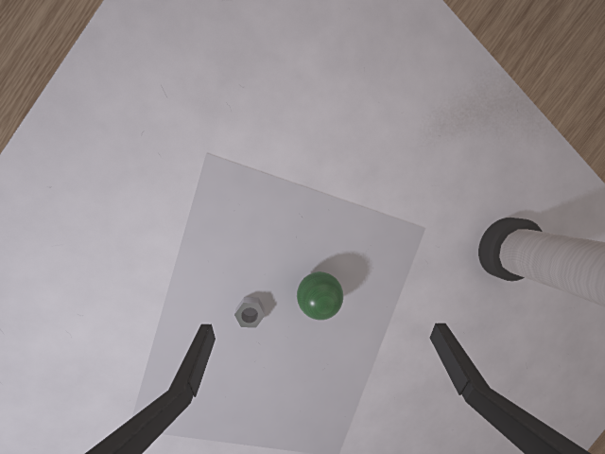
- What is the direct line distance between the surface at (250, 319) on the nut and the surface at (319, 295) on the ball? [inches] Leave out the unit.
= 4.1
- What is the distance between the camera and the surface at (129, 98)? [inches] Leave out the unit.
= 10.4
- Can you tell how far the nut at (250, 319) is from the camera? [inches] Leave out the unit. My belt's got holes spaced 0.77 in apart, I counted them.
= 12.3
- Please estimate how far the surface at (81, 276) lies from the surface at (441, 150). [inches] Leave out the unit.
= 18.4
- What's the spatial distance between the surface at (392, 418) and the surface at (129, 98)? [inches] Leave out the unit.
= 21.8
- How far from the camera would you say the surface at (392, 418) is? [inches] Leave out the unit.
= 15
